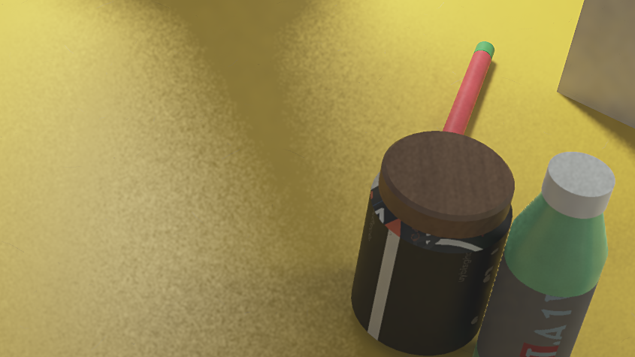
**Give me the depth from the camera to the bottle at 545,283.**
521 millimetres

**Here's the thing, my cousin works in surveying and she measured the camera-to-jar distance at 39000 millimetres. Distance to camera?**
About 539 millimetres, going by the photo. Is 39000 millimetres a typo?

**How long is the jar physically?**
113 millimetres

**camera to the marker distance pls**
757 millimetres

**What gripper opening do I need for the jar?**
68 millimetres

